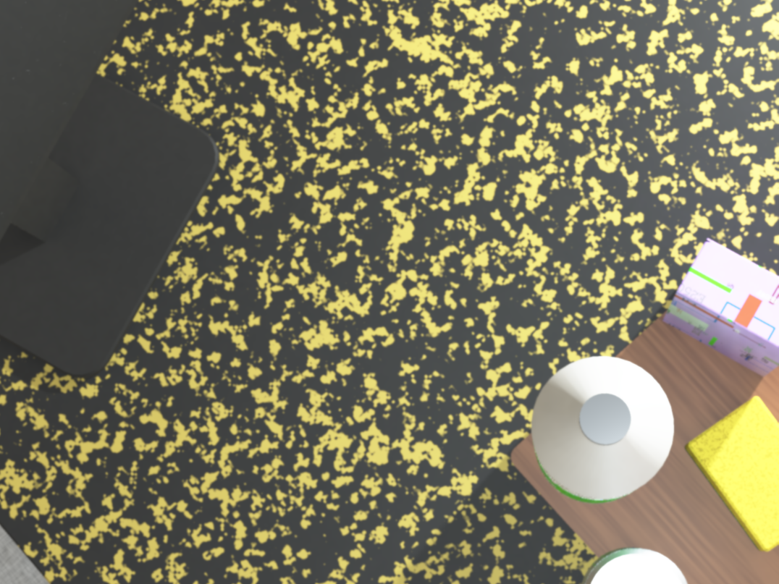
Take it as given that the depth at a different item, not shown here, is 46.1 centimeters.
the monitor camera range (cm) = 121.9
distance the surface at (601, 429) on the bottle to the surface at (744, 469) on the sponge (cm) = 29.2
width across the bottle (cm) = 8.6
